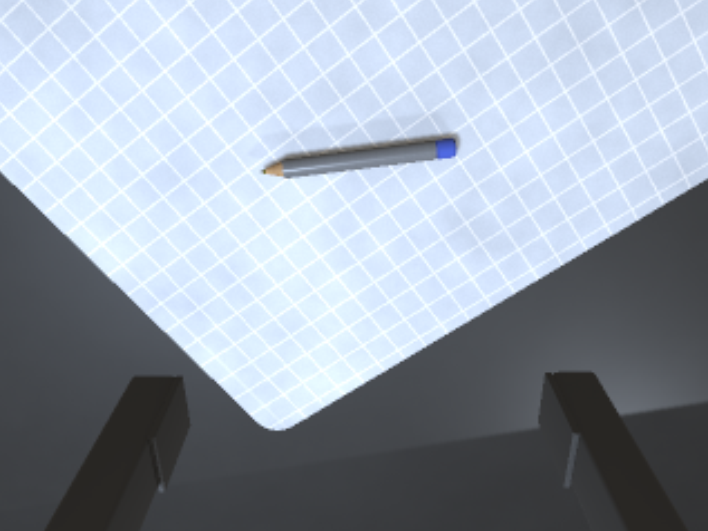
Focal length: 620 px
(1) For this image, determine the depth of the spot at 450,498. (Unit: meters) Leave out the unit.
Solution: 0.403
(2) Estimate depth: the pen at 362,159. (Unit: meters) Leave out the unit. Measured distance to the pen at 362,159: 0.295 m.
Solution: 0.295
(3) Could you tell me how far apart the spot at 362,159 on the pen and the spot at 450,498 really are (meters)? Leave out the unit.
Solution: 0.239
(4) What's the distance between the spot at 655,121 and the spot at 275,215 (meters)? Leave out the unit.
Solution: 0.191
